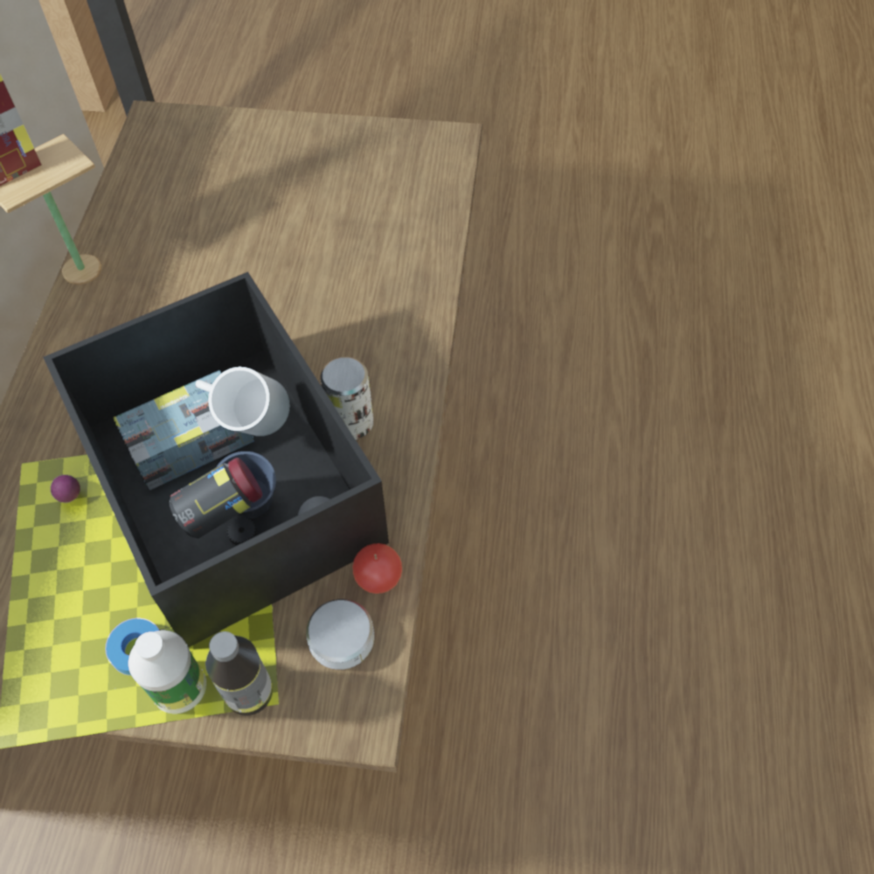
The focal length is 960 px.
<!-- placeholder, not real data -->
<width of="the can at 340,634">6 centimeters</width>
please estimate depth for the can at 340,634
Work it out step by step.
Real size ≈ 8.3 cm
Edges: (308, 644), (371, 623)
Apparent size = √((371 - 308)² + (644 - 623)²) = 66 px
Distance from the camera = focal length × real size / apparent size = 960 × 8.3 / 66 = 120.7 cm
